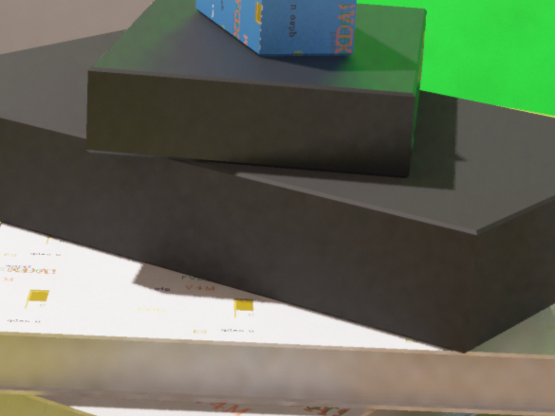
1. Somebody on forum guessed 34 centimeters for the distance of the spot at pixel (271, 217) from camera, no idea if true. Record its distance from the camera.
45.3 centimeters
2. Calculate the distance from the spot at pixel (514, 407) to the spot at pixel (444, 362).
2.1 centimeters
